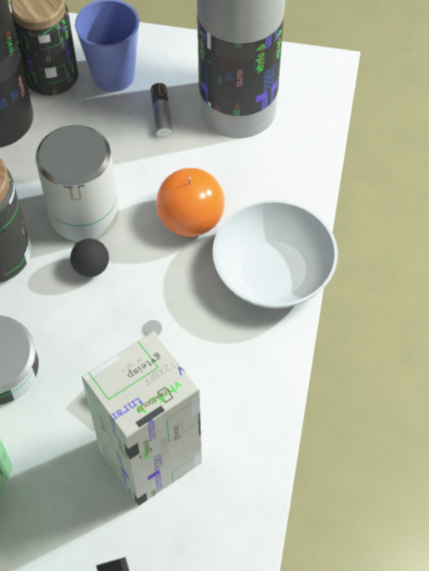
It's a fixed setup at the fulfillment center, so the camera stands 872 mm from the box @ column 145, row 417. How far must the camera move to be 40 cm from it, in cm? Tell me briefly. It works out to 47.2 cm.
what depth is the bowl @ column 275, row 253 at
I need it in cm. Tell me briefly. It's 113.8 cm away.
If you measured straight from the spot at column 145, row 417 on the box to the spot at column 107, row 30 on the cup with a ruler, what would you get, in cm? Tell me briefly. It comes to 53.9 cm.
